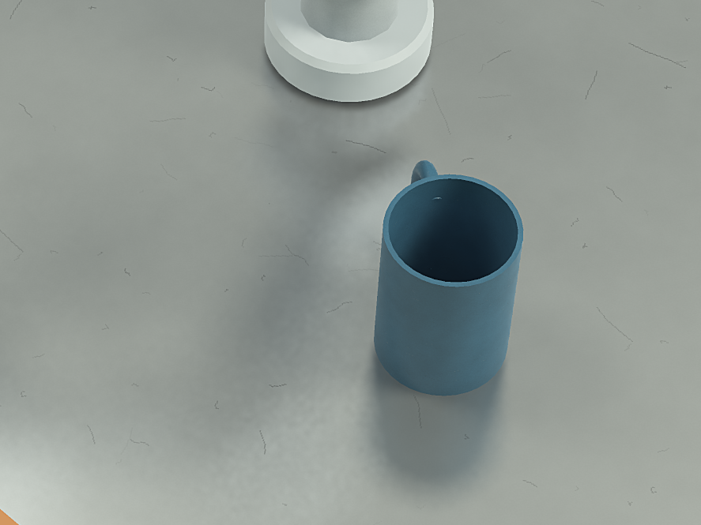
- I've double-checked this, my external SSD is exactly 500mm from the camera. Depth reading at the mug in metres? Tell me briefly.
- 1.72 m from the camera.
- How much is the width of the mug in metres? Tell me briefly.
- Probably around 0.08 m.
